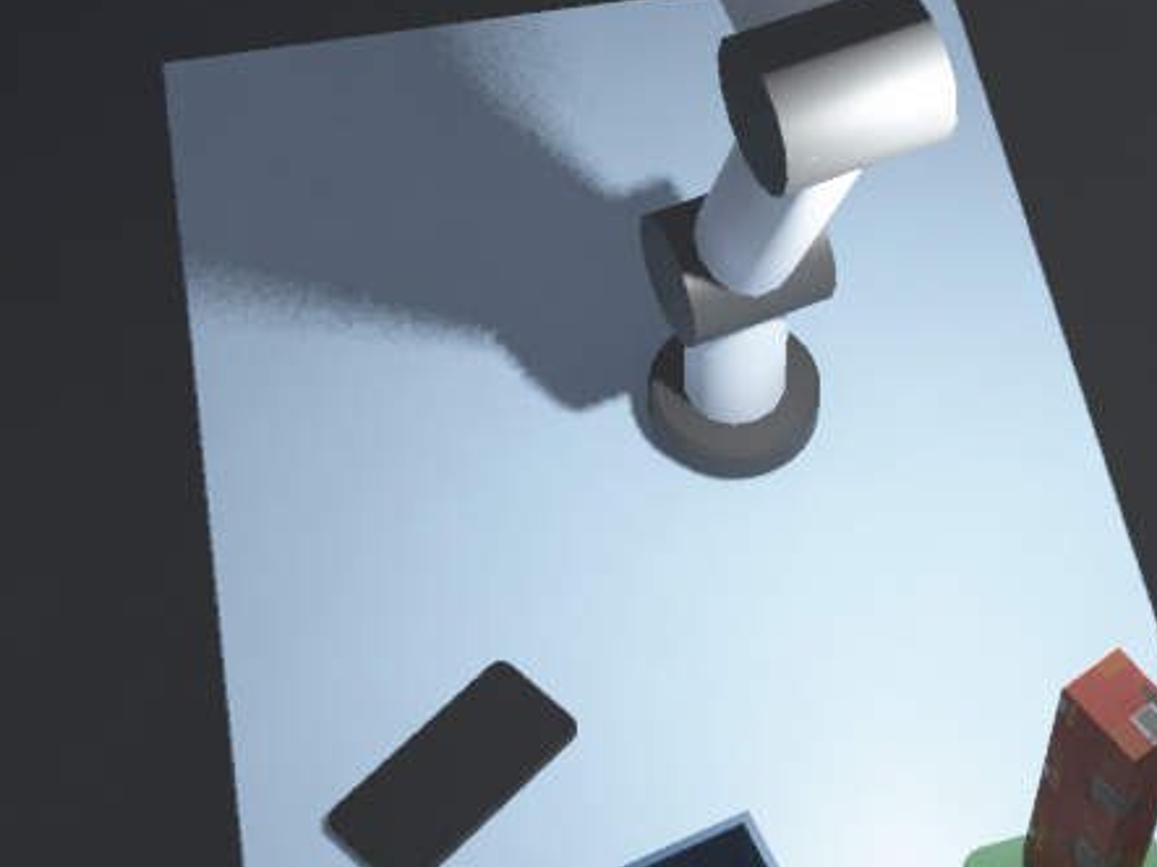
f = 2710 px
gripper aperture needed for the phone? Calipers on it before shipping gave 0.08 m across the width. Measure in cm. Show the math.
Actual span ≈ 8.0 cm, as given
No estimate is needed, so the answer is 8.0 cm.
